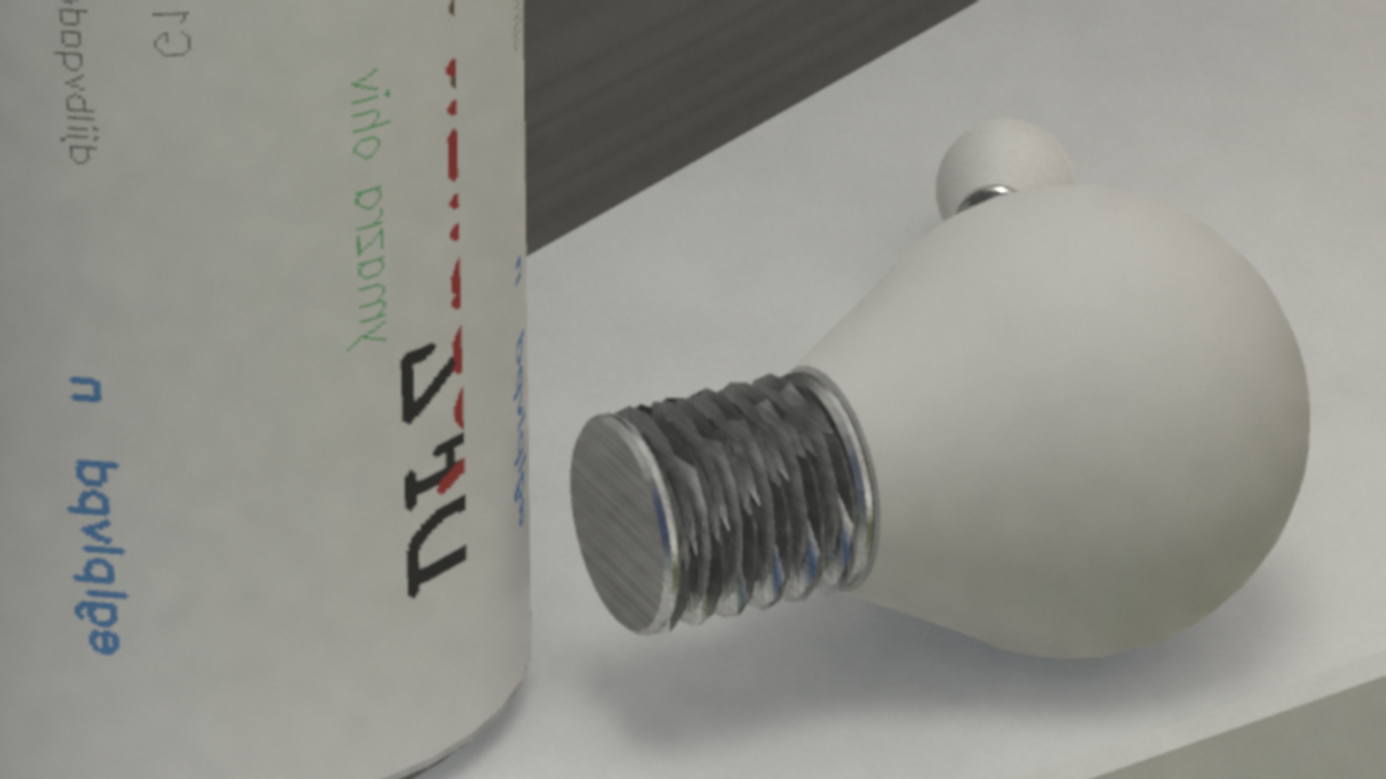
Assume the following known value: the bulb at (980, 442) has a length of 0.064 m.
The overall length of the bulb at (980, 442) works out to 0.064 m.
